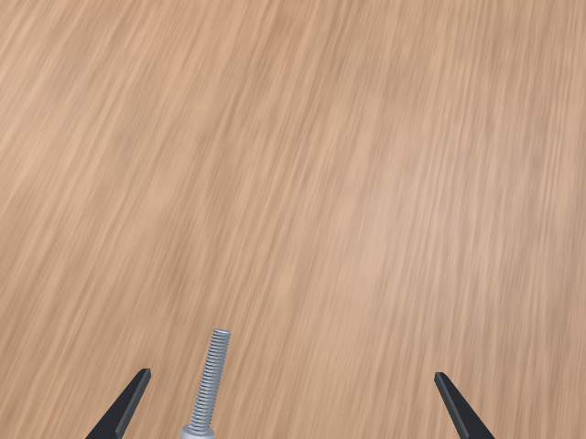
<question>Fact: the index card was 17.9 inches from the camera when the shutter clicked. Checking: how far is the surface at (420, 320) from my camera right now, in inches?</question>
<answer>8.4 inches.</answer>
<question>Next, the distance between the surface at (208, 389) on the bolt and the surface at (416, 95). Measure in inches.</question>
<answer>8.4 inches.</answer>
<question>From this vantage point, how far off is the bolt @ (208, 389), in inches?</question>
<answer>7 inches.</answer>
